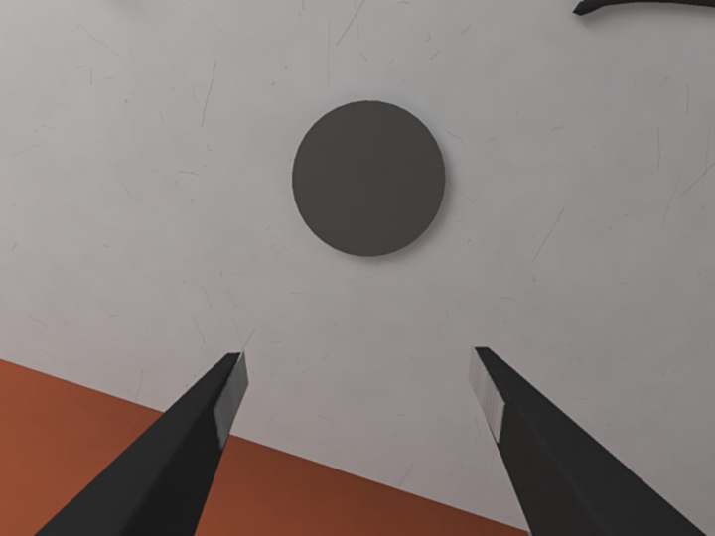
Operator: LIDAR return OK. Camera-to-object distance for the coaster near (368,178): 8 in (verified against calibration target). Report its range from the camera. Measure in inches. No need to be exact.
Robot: 8 in from the camera.
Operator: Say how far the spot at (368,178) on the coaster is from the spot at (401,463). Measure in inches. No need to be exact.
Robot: I get 8 in.
